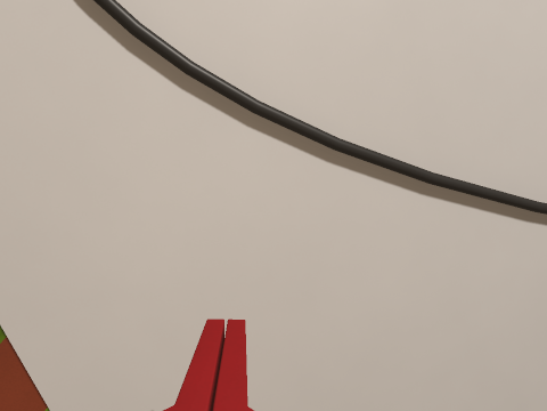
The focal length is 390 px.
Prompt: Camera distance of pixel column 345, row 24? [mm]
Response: roughly 173 mm

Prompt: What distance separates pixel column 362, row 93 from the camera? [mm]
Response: roughly 179 mm

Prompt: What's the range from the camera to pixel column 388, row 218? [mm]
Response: roughly 189 mm

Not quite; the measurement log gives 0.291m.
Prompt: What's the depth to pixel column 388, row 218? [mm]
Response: 291 mm

